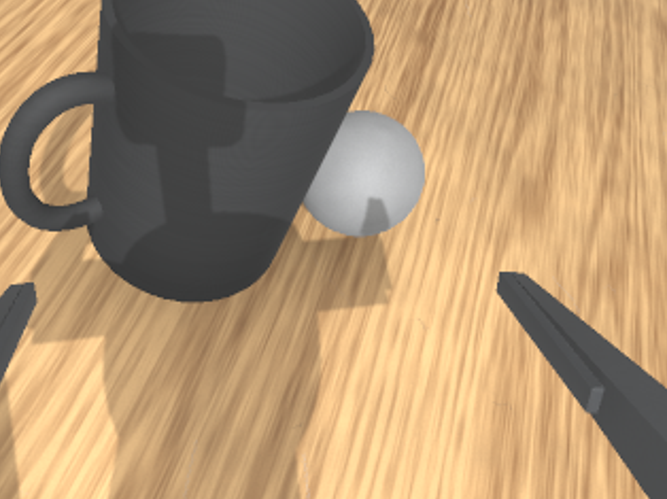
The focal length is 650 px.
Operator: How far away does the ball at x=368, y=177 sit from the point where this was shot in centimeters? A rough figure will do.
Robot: around 27 centimetres
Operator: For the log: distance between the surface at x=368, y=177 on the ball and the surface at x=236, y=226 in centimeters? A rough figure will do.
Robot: around 7 centimetres
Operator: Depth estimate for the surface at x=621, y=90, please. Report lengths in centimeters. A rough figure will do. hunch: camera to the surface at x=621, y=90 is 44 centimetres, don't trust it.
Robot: around 47 centimetres
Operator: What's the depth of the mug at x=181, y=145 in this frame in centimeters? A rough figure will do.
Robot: around 19 centimetres
